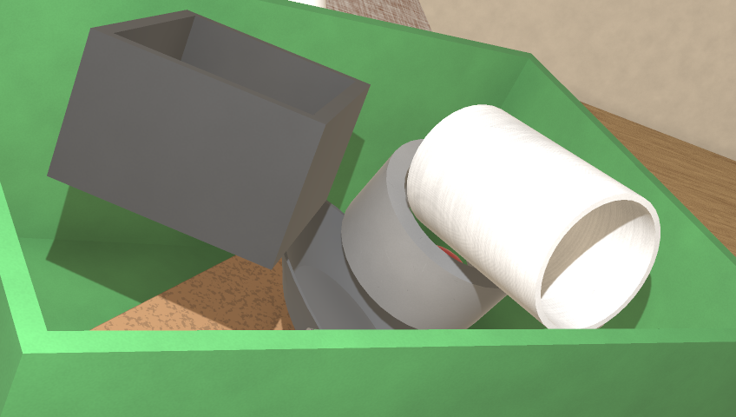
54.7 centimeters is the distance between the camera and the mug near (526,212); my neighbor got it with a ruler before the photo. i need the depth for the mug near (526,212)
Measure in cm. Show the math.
Distance ≈ 54.7 cm (from the question)
So the depth is 54.7 cm.
